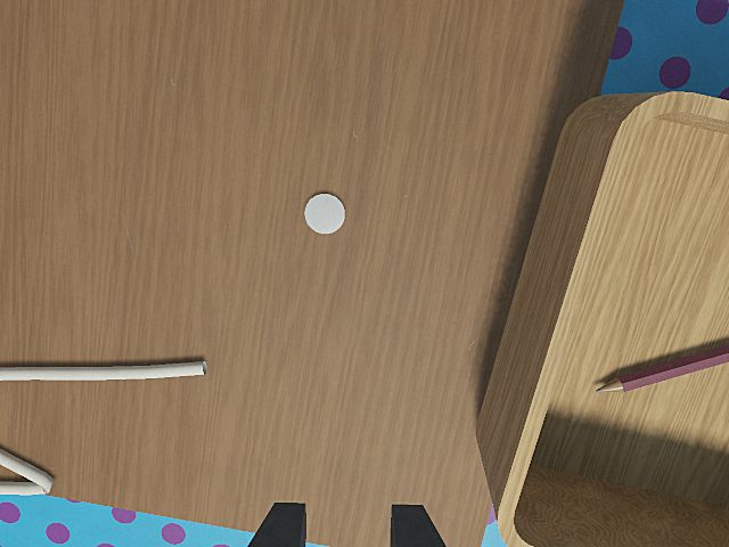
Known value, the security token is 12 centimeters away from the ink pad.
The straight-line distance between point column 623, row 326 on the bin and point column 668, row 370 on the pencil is 3 centimeters.
